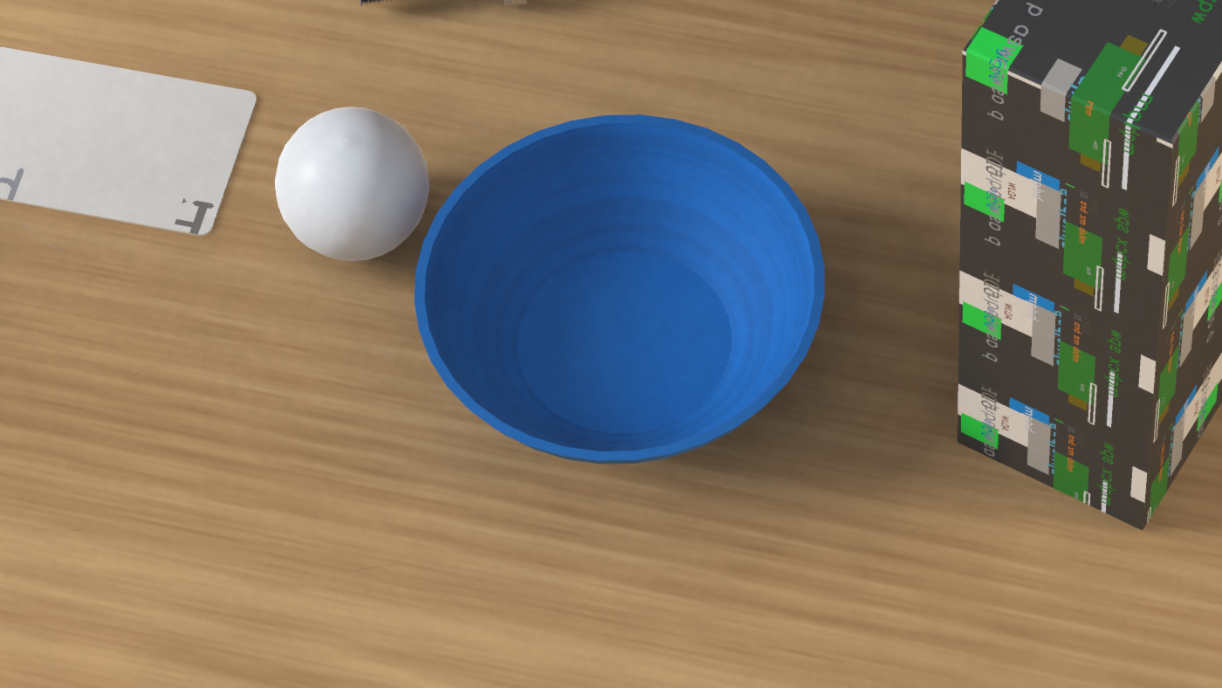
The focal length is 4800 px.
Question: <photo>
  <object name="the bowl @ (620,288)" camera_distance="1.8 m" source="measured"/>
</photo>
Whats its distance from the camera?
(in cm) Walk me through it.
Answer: Distance from the camera ≈ 180.0 cm (as stated)
No estimate is needed, so the answer is 180.0 cm.
